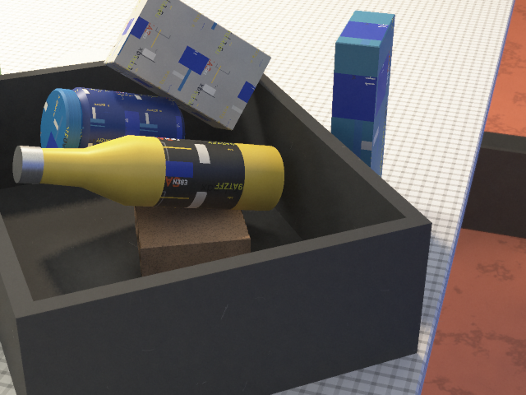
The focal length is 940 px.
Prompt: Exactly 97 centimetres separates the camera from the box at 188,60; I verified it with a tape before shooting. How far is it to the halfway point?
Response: That comes to 48.5 centimetres.

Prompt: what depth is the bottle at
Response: The camera is 89.7 centimetres from the bottle.

